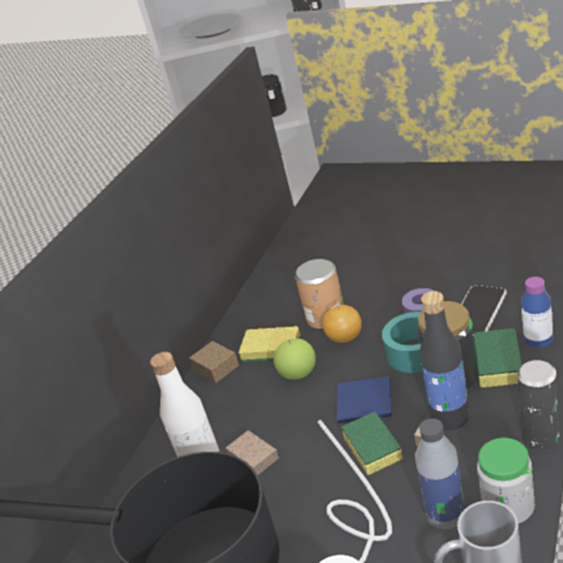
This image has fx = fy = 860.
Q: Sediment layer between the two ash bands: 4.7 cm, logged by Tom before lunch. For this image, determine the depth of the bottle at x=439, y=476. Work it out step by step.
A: Actual size ≈ 5.2 cm
Edges: (419, 477), (459, 470)
Apparent size = √((459 − 419)² + (477 − 470)²) = 41 px
Depth = focal length × actual size / apparent size = 860 × 5.2 / 41 = 109.1 cm
